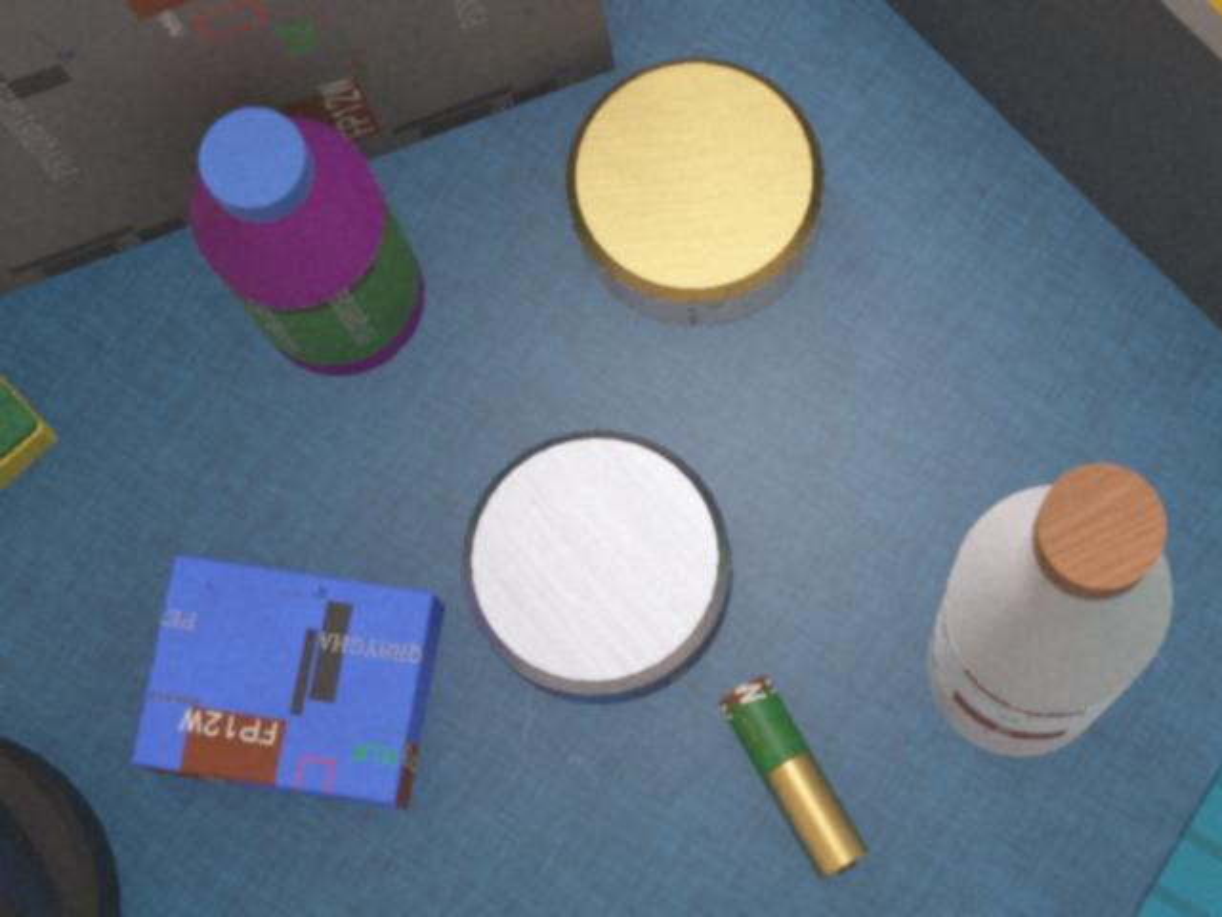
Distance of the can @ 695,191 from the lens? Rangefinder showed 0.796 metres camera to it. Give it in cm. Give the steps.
Depth = 79.6 cm (from the question)
Answer: 79.6 cm
